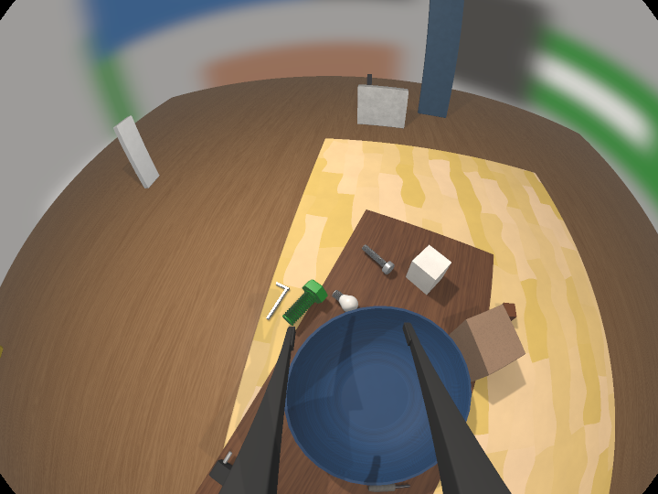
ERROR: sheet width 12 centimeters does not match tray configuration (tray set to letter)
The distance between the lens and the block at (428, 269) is 31.4 centimeters.
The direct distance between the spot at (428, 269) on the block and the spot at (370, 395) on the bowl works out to 17.8 centimeters.
